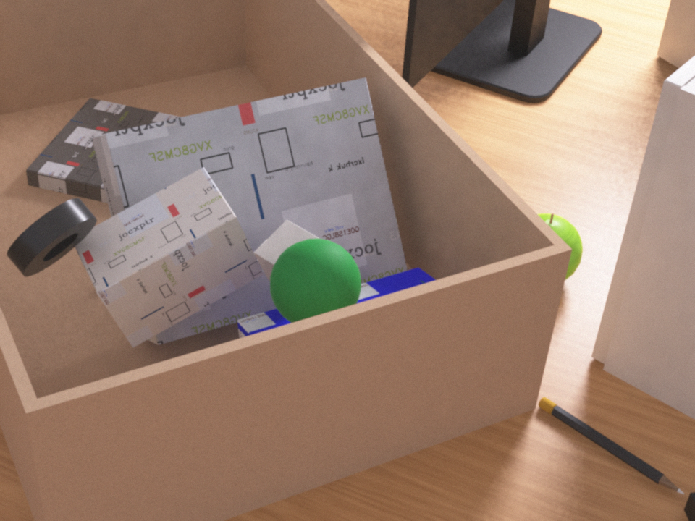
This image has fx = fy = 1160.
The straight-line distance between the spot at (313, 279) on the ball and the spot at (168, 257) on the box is 12 cm.
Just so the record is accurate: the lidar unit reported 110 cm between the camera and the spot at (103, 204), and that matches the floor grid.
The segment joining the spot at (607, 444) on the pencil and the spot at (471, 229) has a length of 20 cm.
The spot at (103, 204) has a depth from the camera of 110 cm.
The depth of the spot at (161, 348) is 96 cm.
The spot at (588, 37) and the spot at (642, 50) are 7 cm apart.
